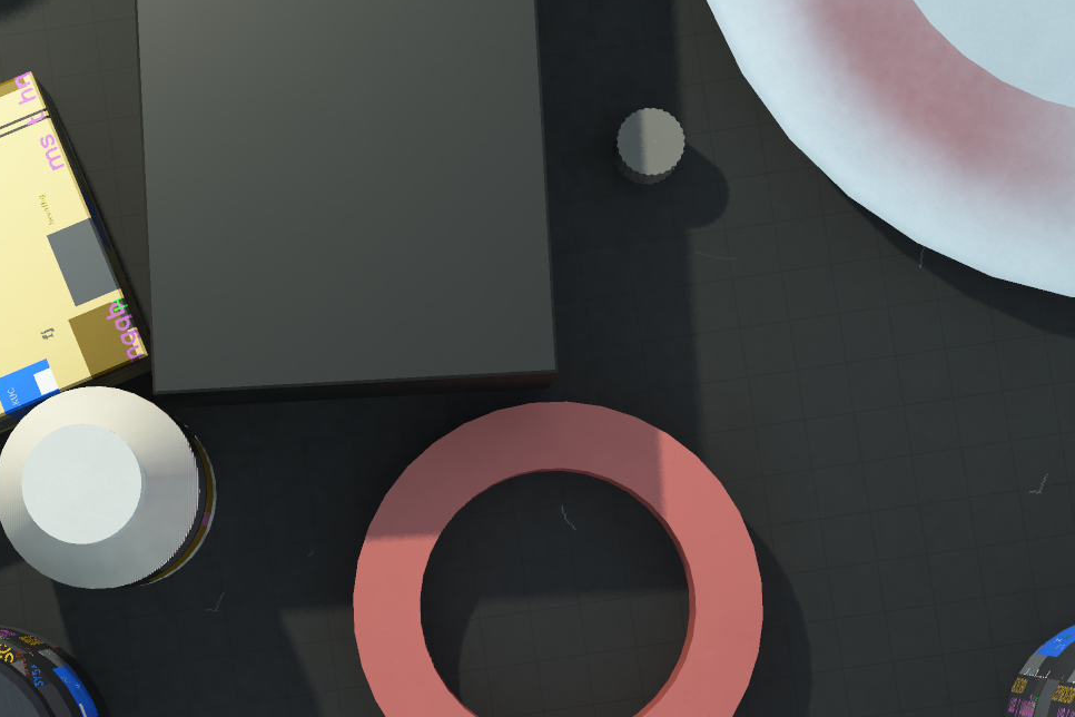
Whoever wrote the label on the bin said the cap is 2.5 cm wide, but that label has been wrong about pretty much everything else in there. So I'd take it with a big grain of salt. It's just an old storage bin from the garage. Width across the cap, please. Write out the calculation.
Distance from the camera ≈ 96.2 cm
Endpoints: (619, 131), (678, 161)
Apparent size = √((678 − 619)² + (161 − 131)²) = 66 px
Focal length ≈ 3450 px
True size = distance from the camera × apparent size / focal length = 96.2 × 66 / 3450 = 1.8 cm
